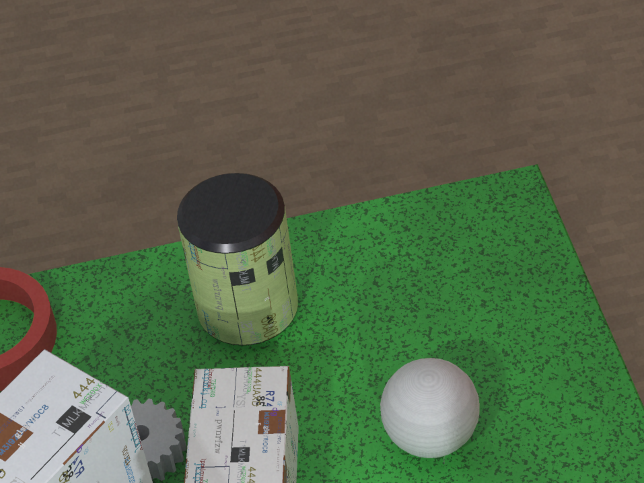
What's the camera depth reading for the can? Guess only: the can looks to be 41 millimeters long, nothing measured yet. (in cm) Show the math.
Actual size ~ 12.5 cm
Opposite edges: (223, 174), (256, 343)
Size in the image = sqrt((256 - 223)**2 + (343 - 174)**2) = 172 px
Focal length ~ 1630 px
Depth = focal length * actual size / size in the image = 1630 * 12.5 / 172 = 118.5 cm
